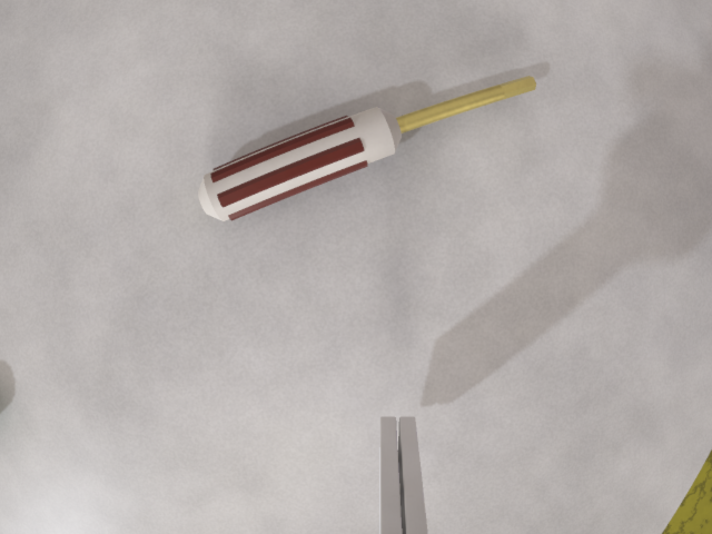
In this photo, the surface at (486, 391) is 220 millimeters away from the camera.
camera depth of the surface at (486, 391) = 220 millimeters.
